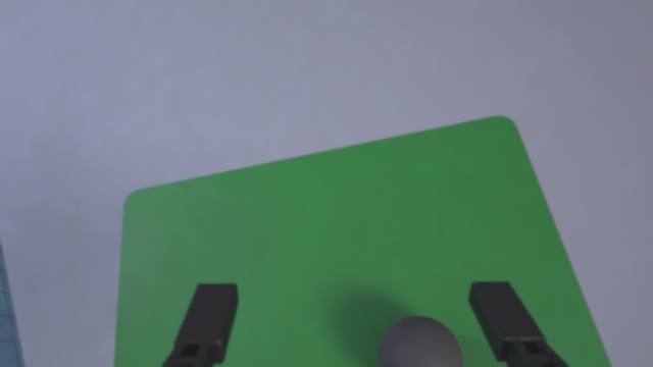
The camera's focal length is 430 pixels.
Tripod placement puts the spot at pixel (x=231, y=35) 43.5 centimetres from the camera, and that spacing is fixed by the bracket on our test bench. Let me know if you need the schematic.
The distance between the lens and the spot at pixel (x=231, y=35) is 43.5 centimetres.
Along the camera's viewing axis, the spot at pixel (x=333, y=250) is 32.7 centimetres out.
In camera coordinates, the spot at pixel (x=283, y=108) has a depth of 38.8 centimetres.
